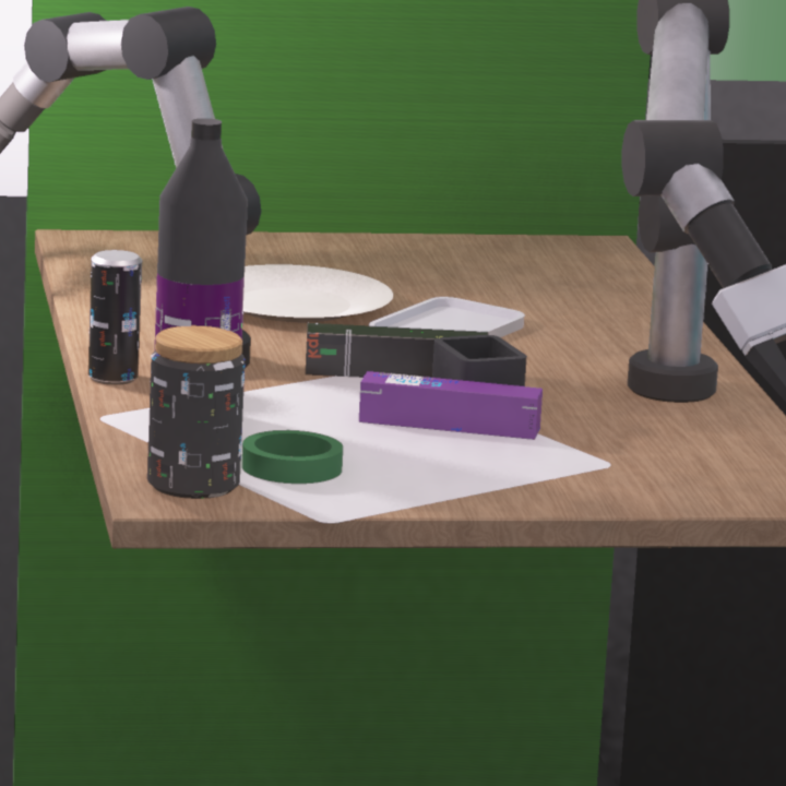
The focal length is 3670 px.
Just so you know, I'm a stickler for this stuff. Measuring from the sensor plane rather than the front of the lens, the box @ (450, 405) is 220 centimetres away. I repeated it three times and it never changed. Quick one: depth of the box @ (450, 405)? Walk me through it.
Depth: about 220.0 cm (from the question)
There's nothing to calculate: the depth is 220.0 cm.
